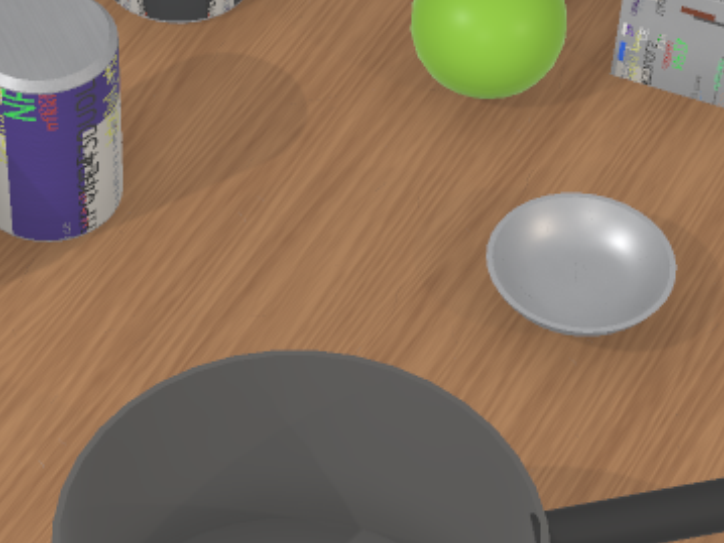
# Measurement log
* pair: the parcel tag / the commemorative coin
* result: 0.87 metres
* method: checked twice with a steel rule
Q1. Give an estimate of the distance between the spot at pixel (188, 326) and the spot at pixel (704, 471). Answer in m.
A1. roughly 0.26 metres

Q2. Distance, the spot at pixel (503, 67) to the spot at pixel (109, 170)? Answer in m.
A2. roughly 0.21 metres

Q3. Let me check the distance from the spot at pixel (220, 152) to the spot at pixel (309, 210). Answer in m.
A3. roughly 0.06 metres

